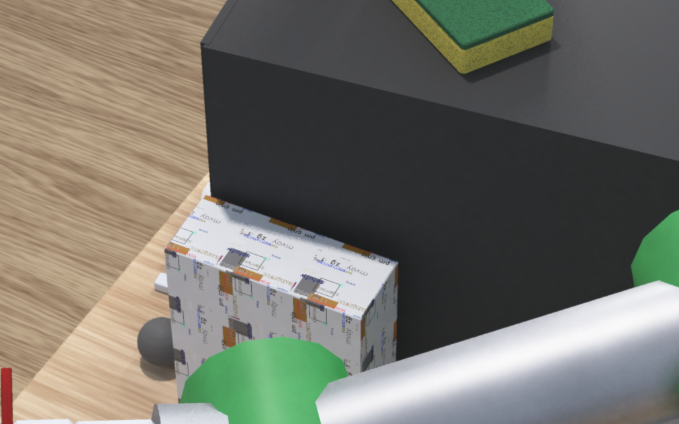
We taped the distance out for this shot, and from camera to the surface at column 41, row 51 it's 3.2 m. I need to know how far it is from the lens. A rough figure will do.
The camera is 3.2 m from the surface at column 41, row 51.
